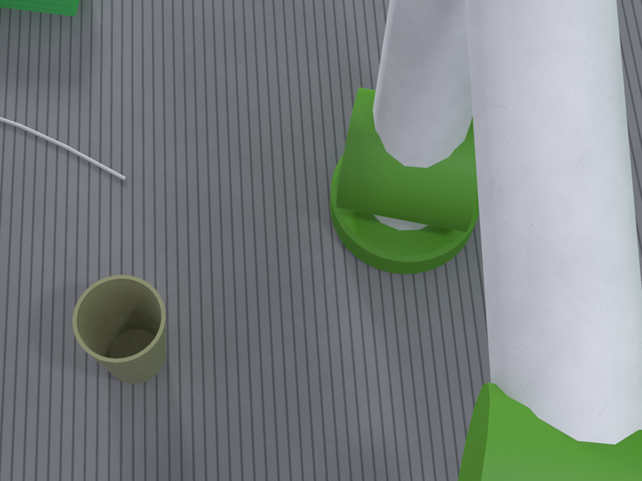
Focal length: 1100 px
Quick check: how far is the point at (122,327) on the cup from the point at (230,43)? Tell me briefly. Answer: 29.1 centimetres or so.
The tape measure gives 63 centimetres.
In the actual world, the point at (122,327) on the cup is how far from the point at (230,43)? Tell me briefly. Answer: 63 centimetres
